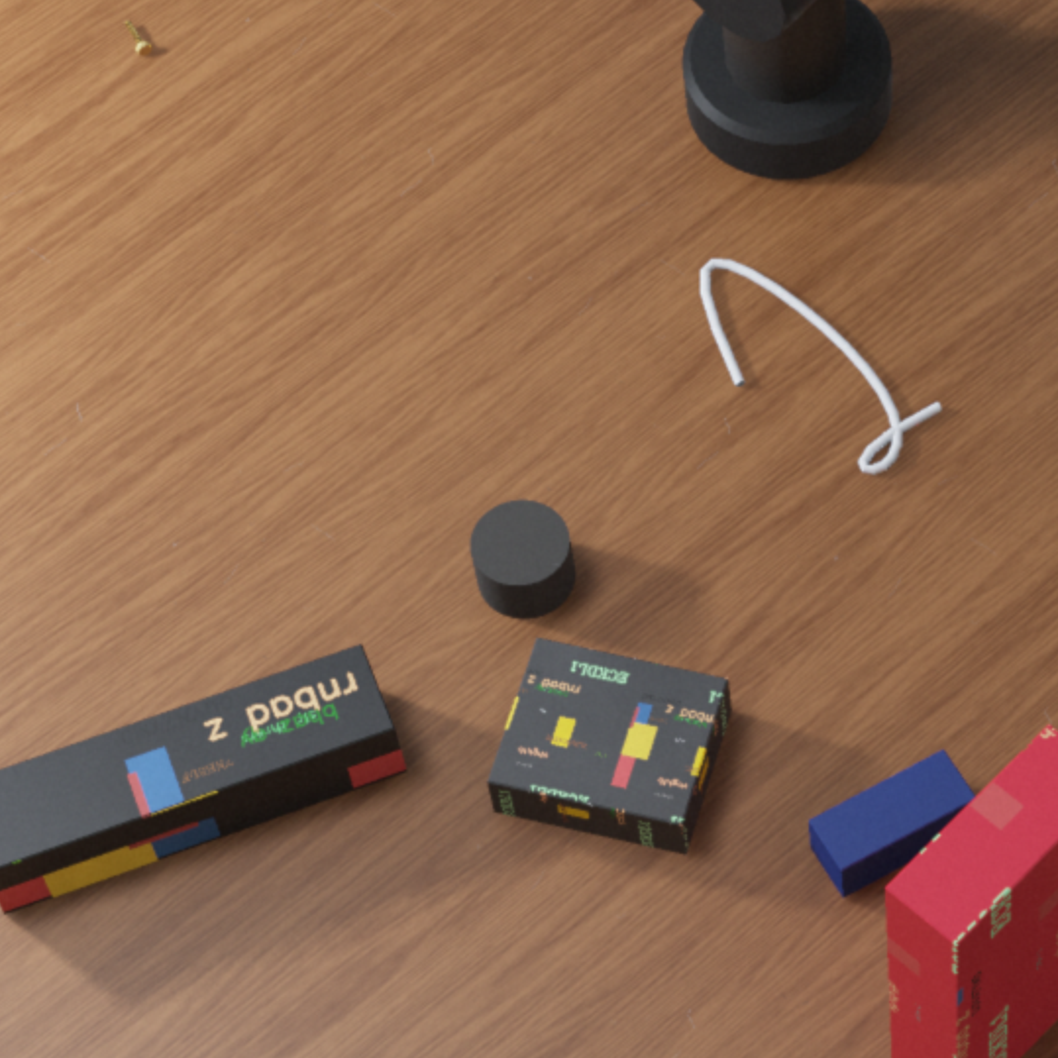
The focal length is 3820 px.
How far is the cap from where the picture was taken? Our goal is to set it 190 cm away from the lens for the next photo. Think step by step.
Actual size ≈ 4.2 cm
Opposite edges: (474, 569), (570, 549)
Size in pixels = √((570 - 474)² + (569 - 549)²) = 98 px
Depth = focal length · actual size / size in pixels = 3820 · 4.2 / 98 = 163.7 cm
